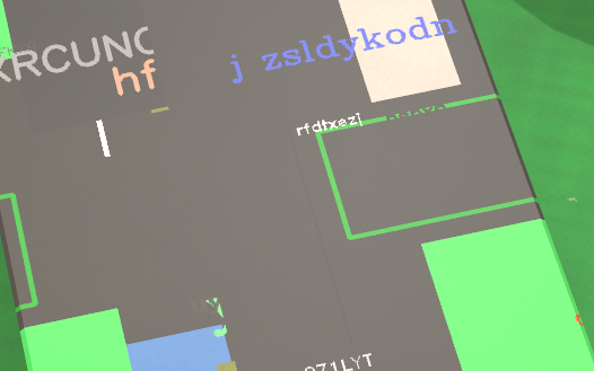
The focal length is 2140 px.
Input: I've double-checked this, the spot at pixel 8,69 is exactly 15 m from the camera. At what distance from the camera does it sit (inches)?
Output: 15 m can't be right. It looks like about 15 in.
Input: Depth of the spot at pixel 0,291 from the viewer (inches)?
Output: 16 in
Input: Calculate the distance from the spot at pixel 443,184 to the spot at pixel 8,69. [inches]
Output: 3 in
